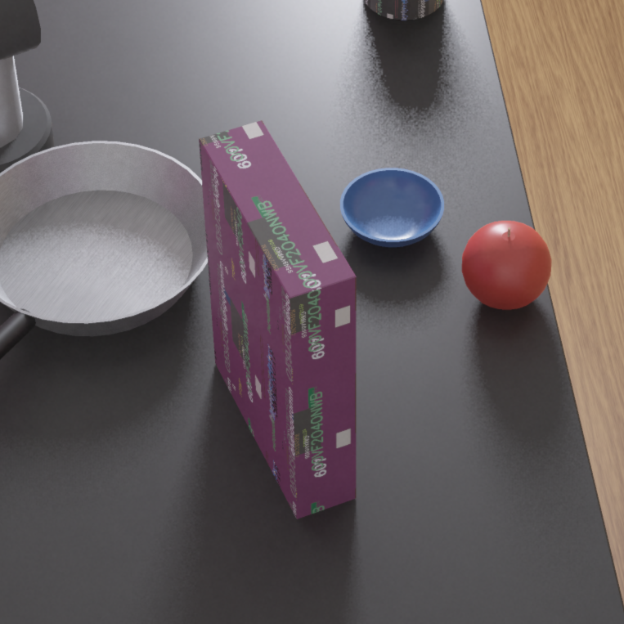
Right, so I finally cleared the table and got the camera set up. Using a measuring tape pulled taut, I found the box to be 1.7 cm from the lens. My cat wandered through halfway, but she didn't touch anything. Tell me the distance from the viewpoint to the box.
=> About 1.71 m, going by the photo. Is 1.7 cm a typo?
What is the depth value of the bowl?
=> 2.13 m
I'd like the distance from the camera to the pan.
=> 2.08 m
